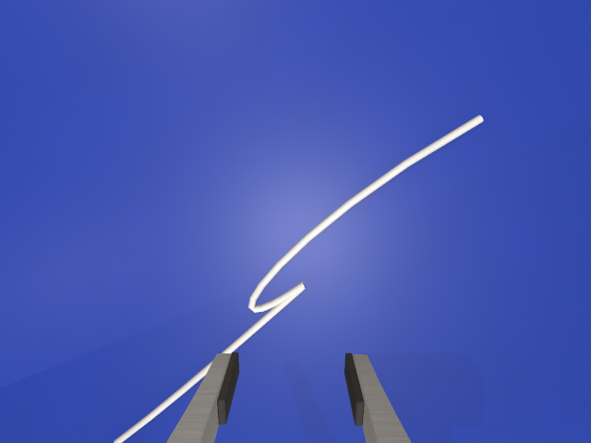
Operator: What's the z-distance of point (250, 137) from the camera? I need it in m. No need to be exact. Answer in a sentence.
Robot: Point (250, 137) is at a depth of 0.15 m.
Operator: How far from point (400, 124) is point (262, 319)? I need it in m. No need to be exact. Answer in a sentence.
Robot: The 3D distance between point (262, 319) and point (400, 124) comes to 0.13 m.
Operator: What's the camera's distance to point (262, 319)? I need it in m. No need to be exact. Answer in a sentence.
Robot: The z-distance from the camera to point (262, 319) is 0.17 m.
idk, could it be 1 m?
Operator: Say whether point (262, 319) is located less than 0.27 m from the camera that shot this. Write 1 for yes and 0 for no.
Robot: 1
